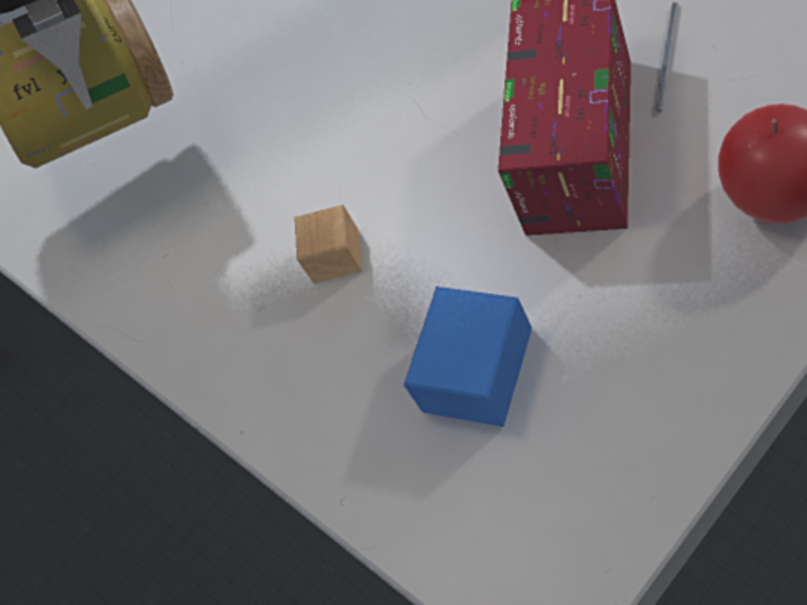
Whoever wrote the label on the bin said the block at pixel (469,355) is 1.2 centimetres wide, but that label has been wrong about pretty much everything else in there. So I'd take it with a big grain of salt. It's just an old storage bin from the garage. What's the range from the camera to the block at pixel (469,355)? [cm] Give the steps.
Real size ≈ 6.0 cm
Edges: (418, 339), (520, 369)
Size in the image = √((520 - 418)² + (369 - 339)²) = 106 px
Focal length ≈ 1360 px
Distance = focal length · real size / size in the image = 1360 · 6.0 / 106 = 77.0 cm
